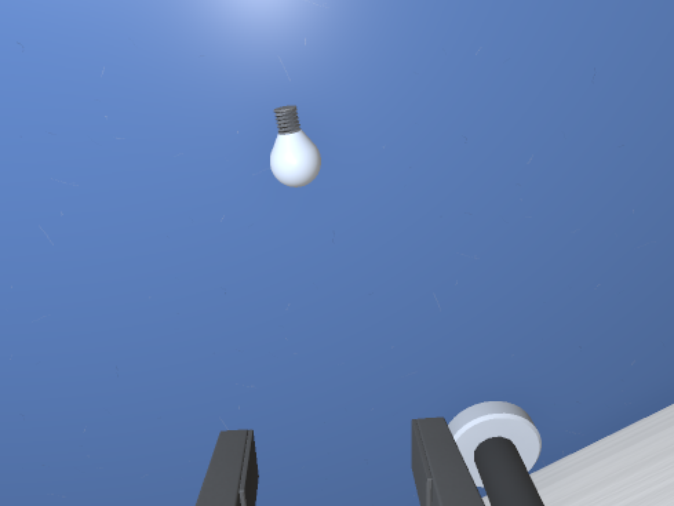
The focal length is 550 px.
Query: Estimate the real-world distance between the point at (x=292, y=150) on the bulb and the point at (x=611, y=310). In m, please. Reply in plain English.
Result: About 0.315 m.
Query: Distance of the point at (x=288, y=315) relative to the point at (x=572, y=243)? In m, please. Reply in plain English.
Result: Estimated: 0.244 m.
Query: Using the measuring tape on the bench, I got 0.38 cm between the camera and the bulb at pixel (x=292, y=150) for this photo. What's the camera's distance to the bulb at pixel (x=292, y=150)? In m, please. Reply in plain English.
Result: 0.38 cm can't be right. It looks like about 0.378 m.
